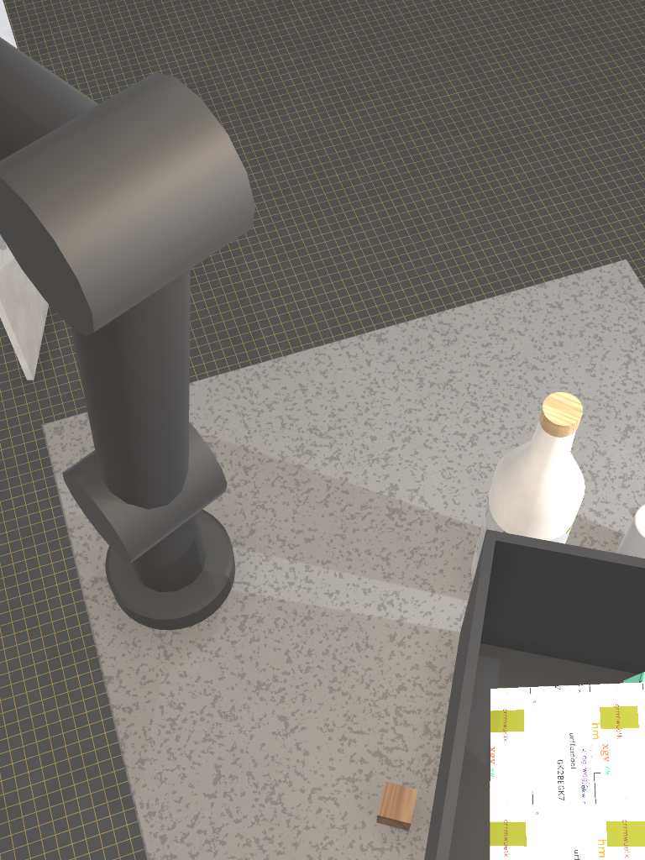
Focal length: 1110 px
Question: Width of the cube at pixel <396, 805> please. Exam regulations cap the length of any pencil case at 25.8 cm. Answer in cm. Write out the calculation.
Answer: Depth ≈ 94.5 cm
Edge pixels: (381, 802), (413, 809)
Apparent size = √((413 - 381)² + (809 - 802)²) = 33 px
Physical size = depth · apparent size / focal length = 94.5 · 33 / 1110 = 2.8 cm
